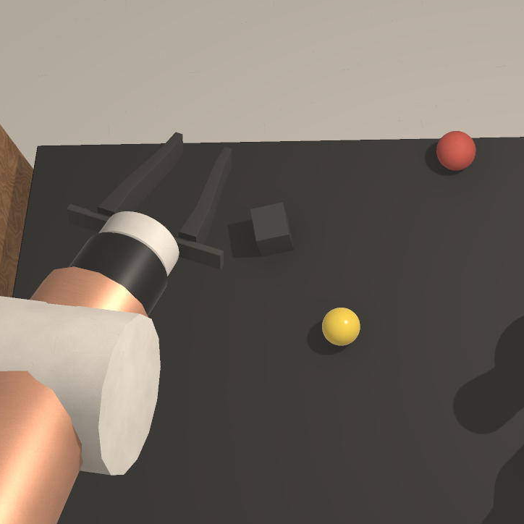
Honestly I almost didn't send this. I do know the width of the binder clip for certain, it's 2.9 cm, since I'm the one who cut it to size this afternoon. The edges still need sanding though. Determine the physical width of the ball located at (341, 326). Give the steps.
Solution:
Depth ~ 102.3 cm
Edges: (327, 339), (354, 313)
Size in the image = sqrt((354 - 327)**2 + (339 - 313)**2) = 37 px
Focal length ~ 1020 px
Actual size = depth * size in the image / focal length = 102.3 * 37 / 1020 = 3.7 cm
